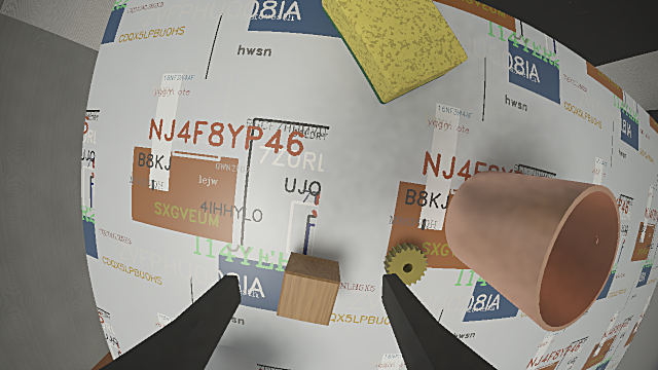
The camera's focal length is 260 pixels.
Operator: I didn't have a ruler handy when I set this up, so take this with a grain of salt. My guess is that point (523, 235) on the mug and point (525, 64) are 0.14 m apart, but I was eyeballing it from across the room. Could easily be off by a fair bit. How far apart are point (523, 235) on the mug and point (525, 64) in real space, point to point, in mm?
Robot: About 174 mm, straight-line.
